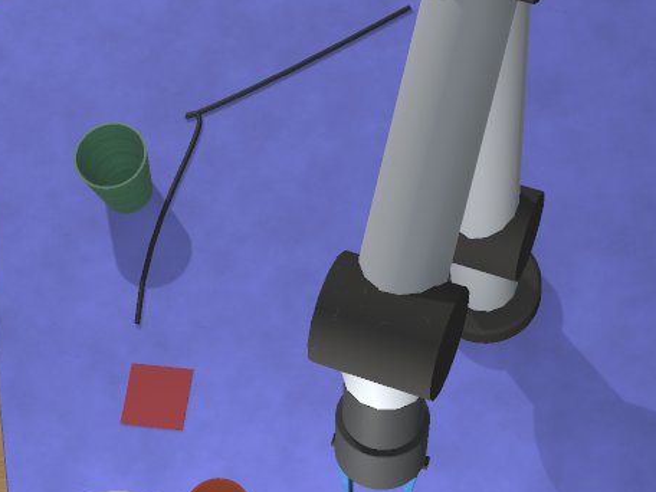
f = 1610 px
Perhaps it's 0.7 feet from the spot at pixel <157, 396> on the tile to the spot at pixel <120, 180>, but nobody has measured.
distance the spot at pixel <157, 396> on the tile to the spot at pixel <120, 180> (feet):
0.9
